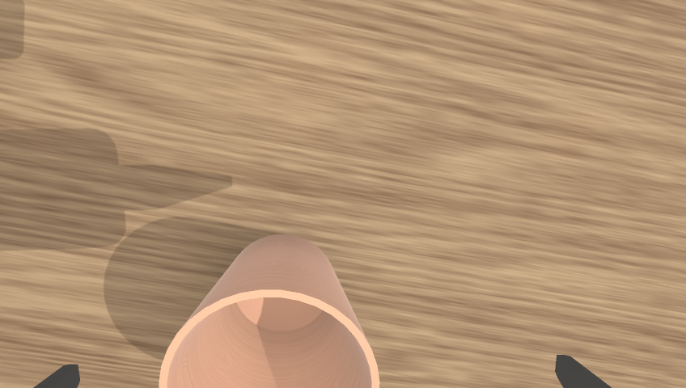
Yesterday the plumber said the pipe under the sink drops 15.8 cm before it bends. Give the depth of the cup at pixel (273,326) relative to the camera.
Along the camera's viewing axis, the cup at pixel (273,326) is 31.2 cm out.
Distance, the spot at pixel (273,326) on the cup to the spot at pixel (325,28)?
Straight-line distance, the spot at pixel (273,326) on the cup to the spot at pixel (325,28): 16.2 cm.
